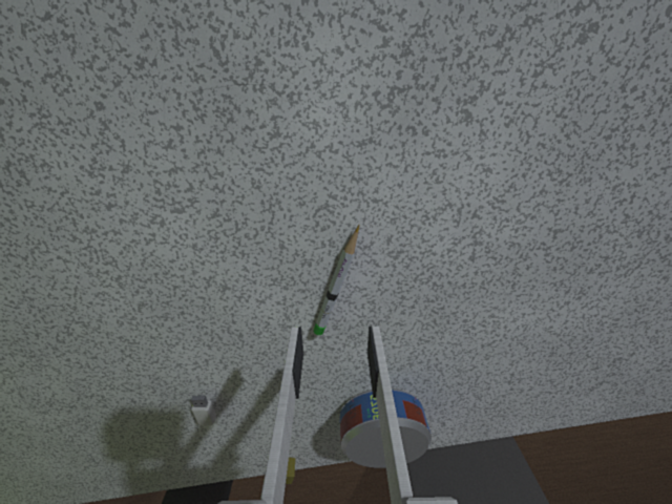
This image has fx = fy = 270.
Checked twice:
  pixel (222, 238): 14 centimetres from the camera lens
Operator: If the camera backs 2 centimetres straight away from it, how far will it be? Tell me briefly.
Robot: That would be 16 centimetres.
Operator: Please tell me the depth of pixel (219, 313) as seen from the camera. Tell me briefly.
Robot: The depth is 16.5 centimetres.
